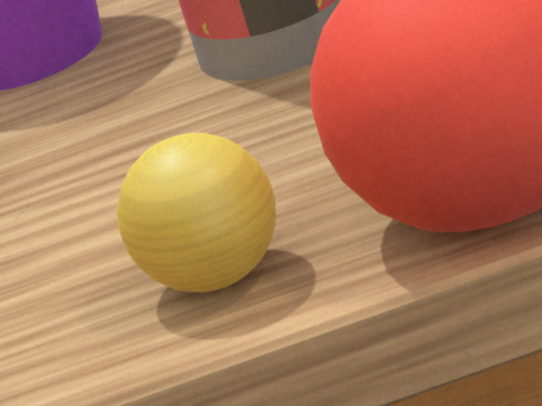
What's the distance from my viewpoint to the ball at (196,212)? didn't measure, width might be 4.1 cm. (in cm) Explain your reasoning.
Actual size ≈ 4.2 cm
Opposite edges: (121, 237), (271, 187)
Apparent size = √((271 - 121)² + (237 - 187)²) = 158 px
Focal length ≈ 2290 px
Depth = focal length · actual size / apparent size = 2290 · 4.2 / 158 = 60.9 cm
